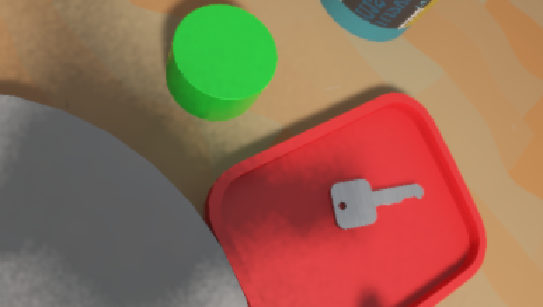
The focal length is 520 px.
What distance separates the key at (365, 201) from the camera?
23.6 centimeters
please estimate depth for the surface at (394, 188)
24.4 centimeters
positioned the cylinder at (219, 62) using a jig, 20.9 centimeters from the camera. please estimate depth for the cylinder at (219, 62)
20.9 centimeters
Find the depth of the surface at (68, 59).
21.7 centimeters
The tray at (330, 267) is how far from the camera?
22.6 centimeters
